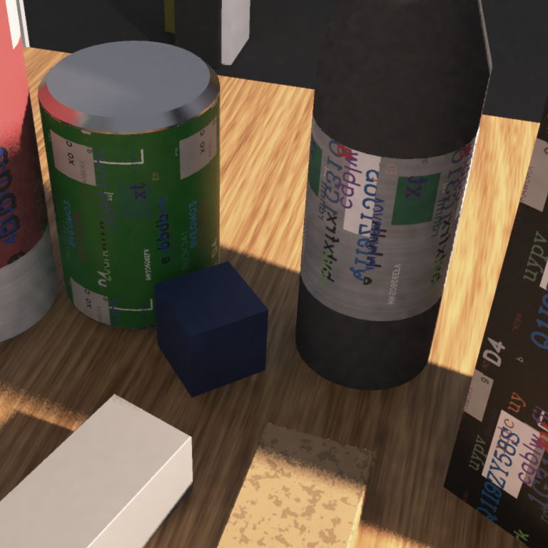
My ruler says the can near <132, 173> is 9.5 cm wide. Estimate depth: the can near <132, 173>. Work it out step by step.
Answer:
Real span ≈ 9.5 cm (as stated)
Endpoints: (51, 185), (219, 185)
Span in the image = 219 - 51 = 168 px
Focal length ≈ 890 px
Depth = focal length × real span / span in the image = 890 × 9.5 / 168 = 50.3 cm
